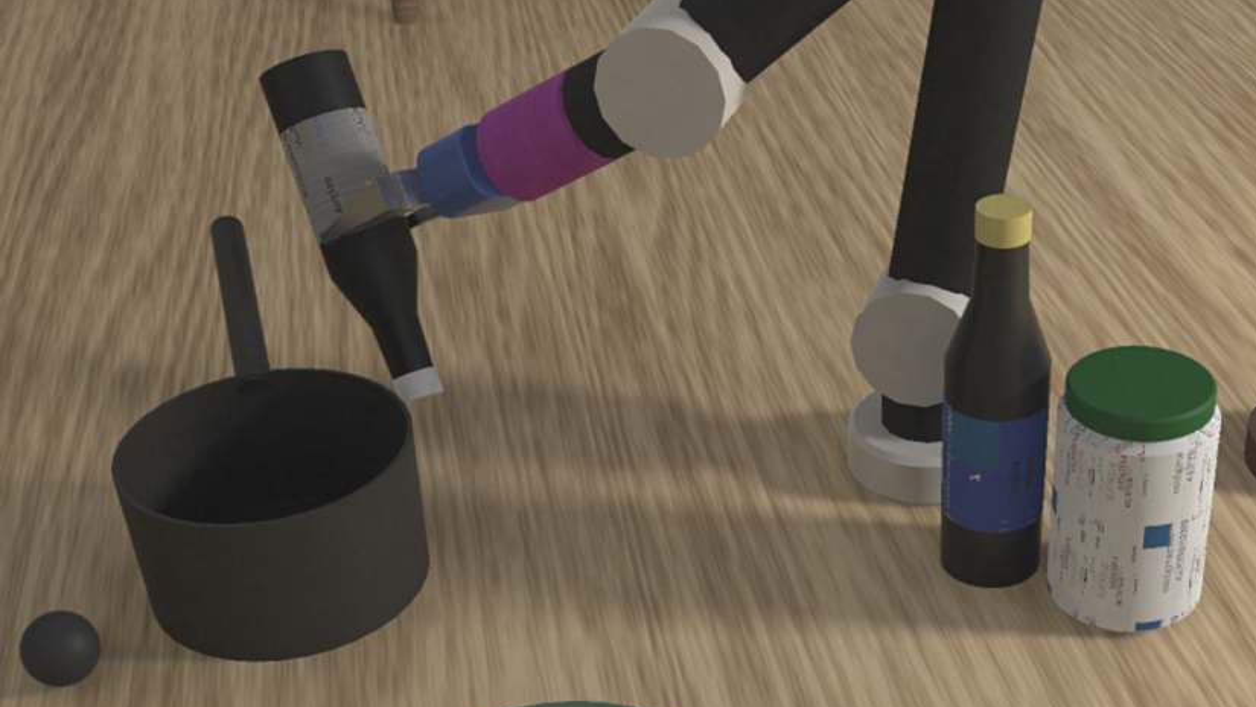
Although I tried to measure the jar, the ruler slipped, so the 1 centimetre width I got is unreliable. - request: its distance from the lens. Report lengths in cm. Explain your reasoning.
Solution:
Actual size ≈ 8.5 cm
Edges: (1052, 484), (1210, 493)
Apparent size = √((1210 - 1052)² + (493 - 484)²) = 158 px
Focal length ≈ 1930 px
Depth = focal length · actual size / apparent size = 1930 · 8.5 / 158 = 103.8 cm
